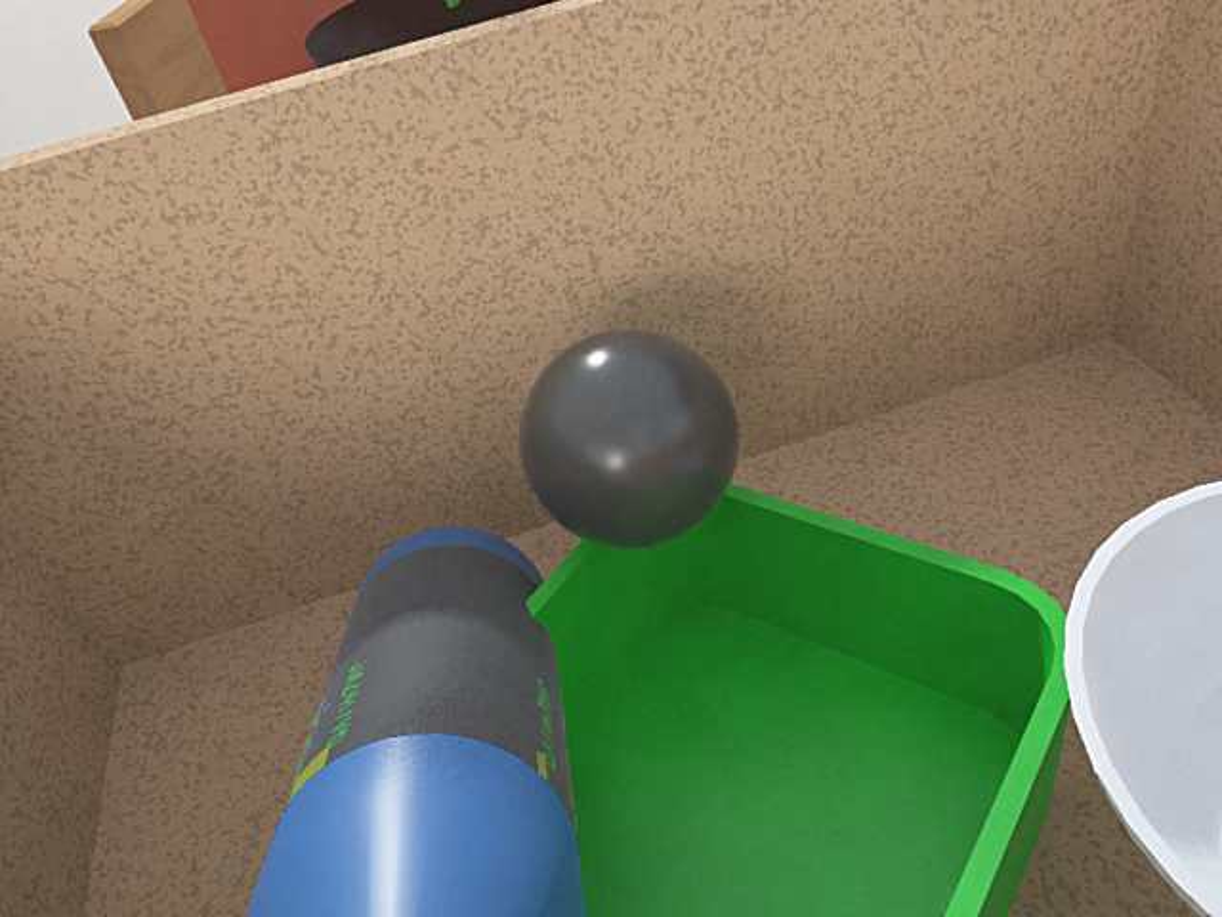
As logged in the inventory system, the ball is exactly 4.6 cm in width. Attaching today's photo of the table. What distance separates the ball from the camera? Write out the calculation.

Actual size ≈ 4.6 cm, as given
Endpoints: (520, 438), (739, 438)
Apparent size = 739 - 520 = 219 px
Focal length ≈ 980 px
Distance from the camera = focal length × actual size / apparent size = 980 × 4.6 / 219 = 20.6 cm
